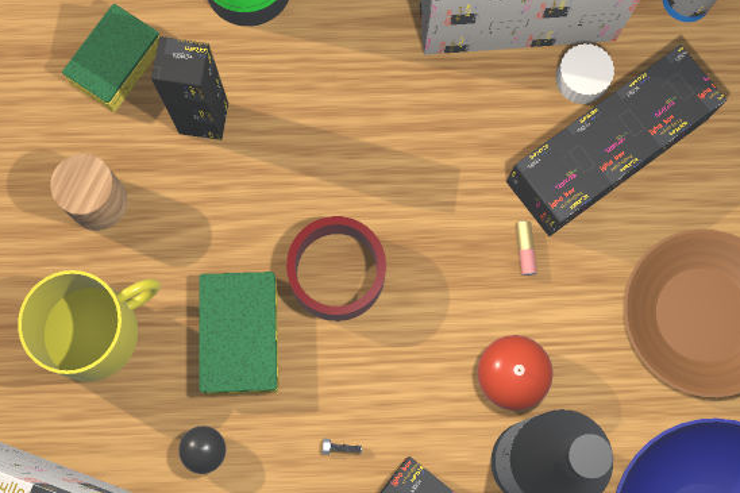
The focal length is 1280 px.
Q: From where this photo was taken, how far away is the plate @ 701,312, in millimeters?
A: ~1198 millimetres
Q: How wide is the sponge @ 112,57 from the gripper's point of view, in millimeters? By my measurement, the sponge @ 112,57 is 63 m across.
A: That 63 m doesn't fit this picture. I'd estimate 63 millimetres.
